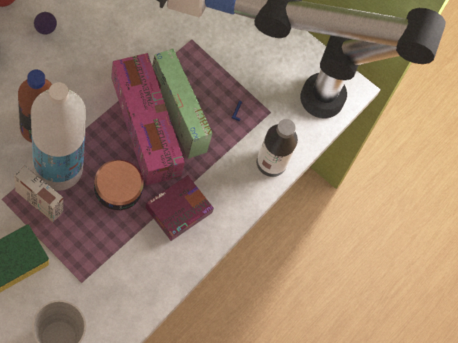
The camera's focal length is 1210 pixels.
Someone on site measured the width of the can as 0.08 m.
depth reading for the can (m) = 1.99
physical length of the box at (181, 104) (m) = 0.18
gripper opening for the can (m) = 0.08
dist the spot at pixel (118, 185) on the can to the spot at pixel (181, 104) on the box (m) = 0.17
